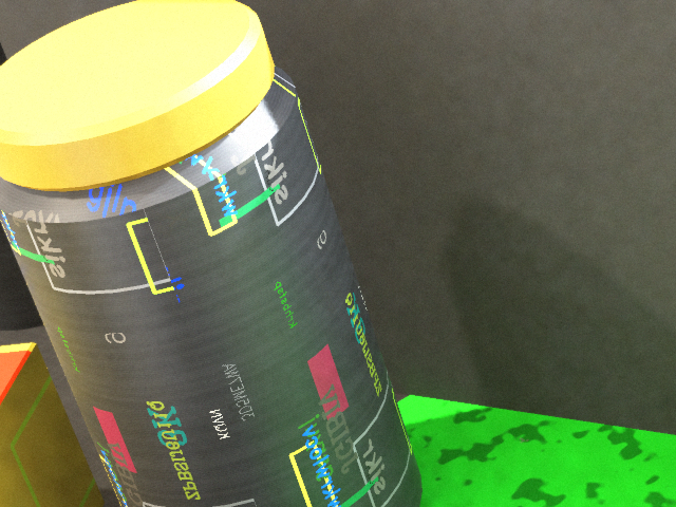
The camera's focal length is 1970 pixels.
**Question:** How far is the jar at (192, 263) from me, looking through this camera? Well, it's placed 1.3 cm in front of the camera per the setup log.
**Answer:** That 1.3 cm doesn't fit this picture. I'd estimate 43.5 cm.

